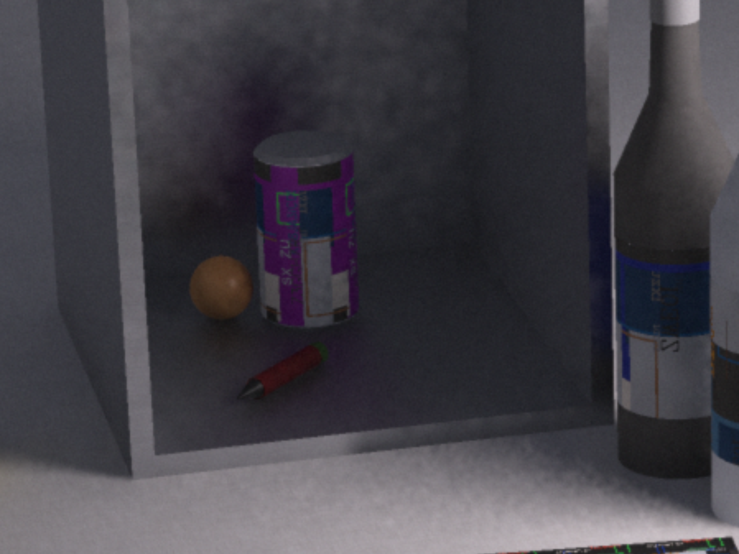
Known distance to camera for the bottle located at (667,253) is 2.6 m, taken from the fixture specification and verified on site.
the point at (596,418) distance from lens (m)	2.73
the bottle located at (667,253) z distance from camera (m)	2.6
